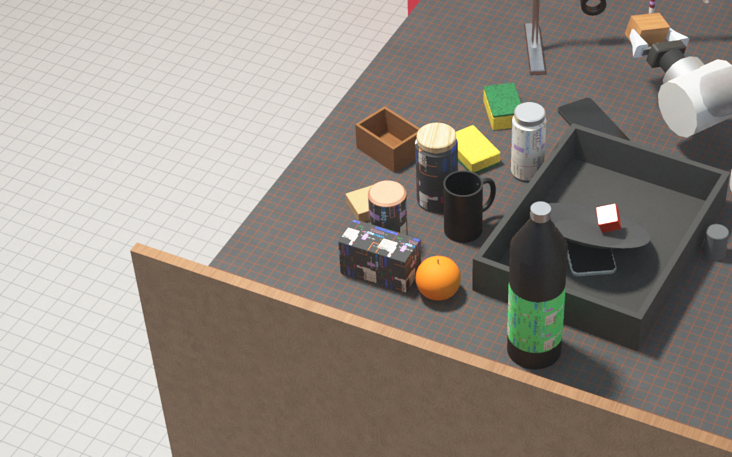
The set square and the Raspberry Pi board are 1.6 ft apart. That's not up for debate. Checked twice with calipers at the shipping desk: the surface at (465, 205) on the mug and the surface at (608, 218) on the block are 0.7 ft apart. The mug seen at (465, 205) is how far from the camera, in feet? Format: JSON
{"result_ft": 7.5}

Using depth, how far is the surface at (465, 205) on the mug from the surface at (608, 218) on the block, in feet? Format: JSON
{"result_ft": 0.7}

